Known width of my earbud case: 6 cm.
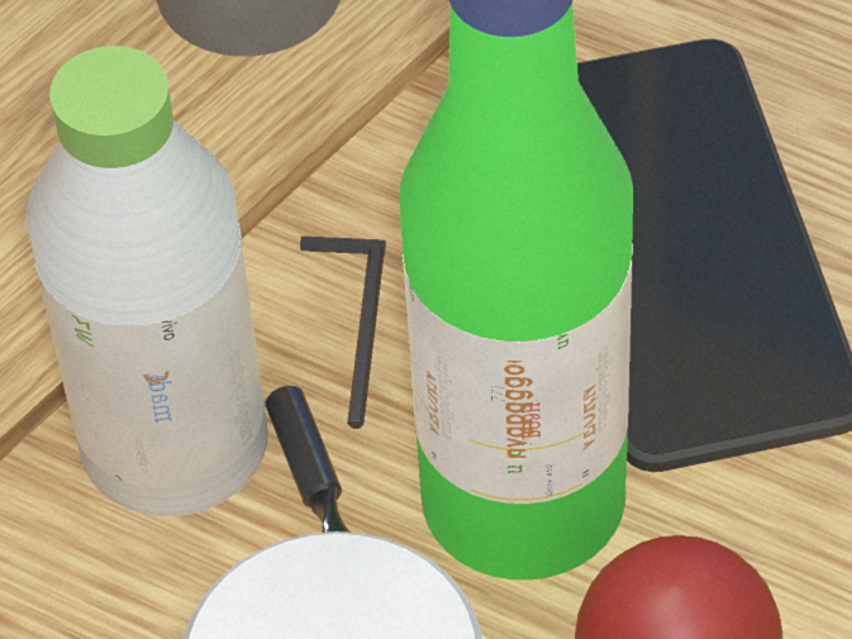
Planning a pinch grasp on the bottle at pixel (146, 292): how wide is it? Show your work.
Depth ~ 84.1 cm
Endpoints: (43, 295), (244, 265)
Span in the image = sqrt((244 - 43)**2 + (295 - 265)**2) = 203 px
Focal length ~ 3130 px
Physical span = depth * span in the image / focal length = 84.1 * 203 / 3130 = 5.5 cm
